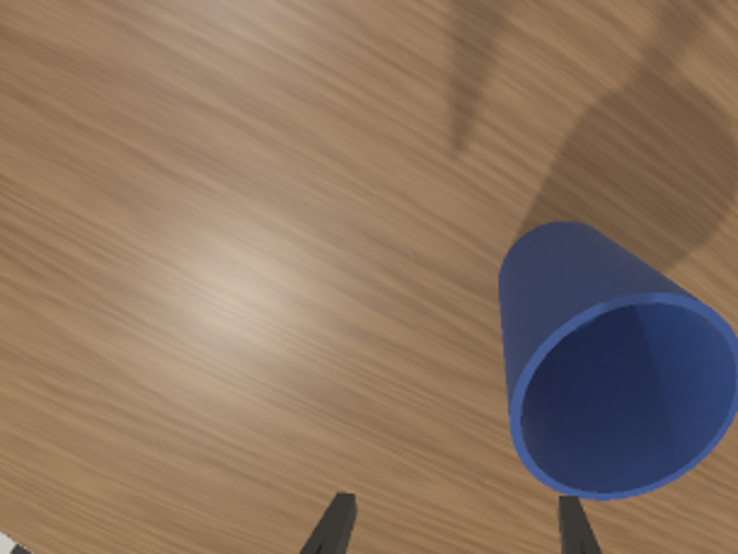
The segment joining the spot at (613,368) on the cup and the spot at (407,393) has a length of 86 millimetres.
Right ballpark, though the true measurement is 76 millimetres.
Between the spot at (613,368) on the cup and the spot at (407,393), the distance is 76 millimetres.
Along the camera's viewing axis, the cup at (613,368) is 200 millimetres out.
